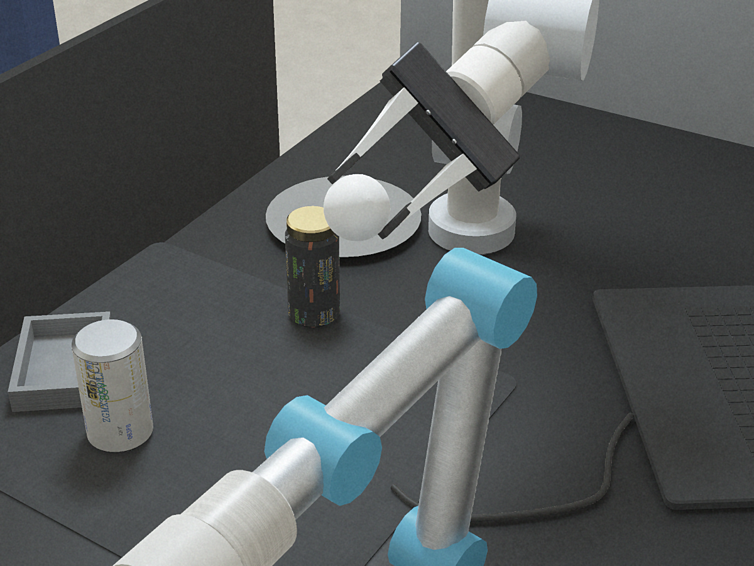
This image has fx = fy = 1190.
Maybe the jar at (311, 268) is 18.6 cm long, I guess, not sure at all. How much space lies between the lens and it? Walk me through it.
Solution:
True size ≈ 13.8 cm
Endpoints: (311, 206), (313, 327)
Size in the image = √((313 - 311)² + (327 - 206)²) = 121 px
Distance = focal length · true size / size in the image = 1190 · 13.8 / 121 = 135.7 cm
